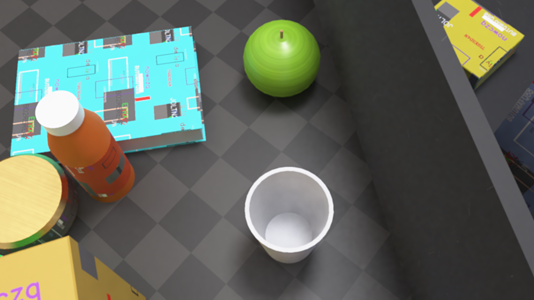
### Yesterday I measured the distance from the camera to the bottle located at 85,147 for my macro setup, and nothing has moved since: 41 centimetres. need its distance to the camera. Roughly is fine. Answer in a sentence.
The camera is 41 centimetres from the bottle located at 85,147.

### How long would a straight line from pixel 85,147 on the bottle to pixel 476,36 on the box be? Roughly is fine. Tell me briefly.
Straight line: 38 centimetres.

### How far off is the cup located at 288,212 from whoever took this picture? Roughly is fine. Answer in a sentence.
It's 48 centimetres away.

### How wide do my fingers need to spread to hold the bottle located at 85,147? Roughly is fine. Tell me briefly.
4 centimetres

